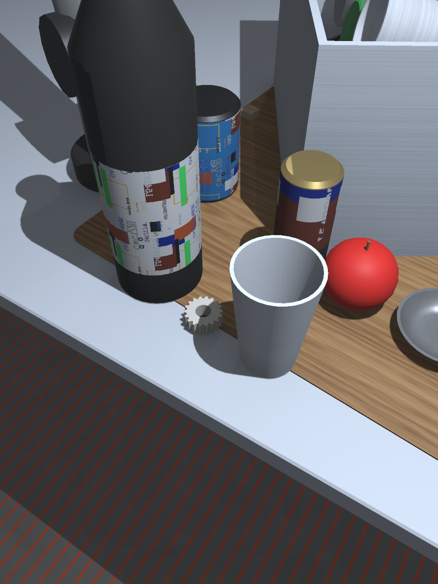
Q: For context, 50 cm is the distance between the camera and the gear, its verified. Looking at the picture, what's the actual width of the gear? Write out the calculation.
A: Depth = 50.0 cm, as given
Opposite edges: (184, 316), (222, 316)
Span in pixels = 222 - 184 = 38 px
Focal length ≈ 520 px
Physical span = depth · span in pixels / focal length = 50.0 · 38 / 520 = 3.7 cm
